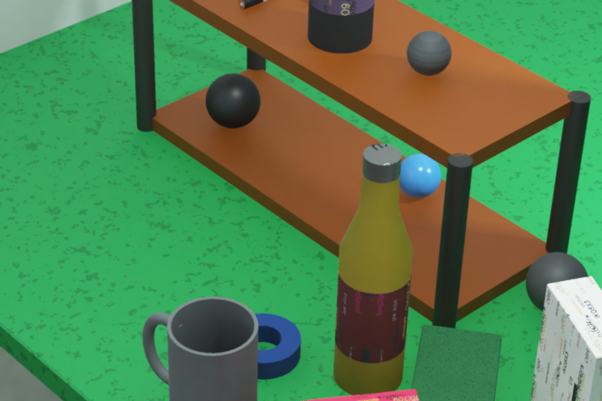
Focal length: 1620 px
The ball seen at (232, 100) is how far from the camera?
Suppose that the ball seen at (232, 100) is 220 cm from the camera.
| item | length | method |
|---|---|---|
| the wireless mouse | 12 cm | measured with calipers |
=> 220 cm
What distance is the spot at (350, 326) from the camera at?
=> 180 cm
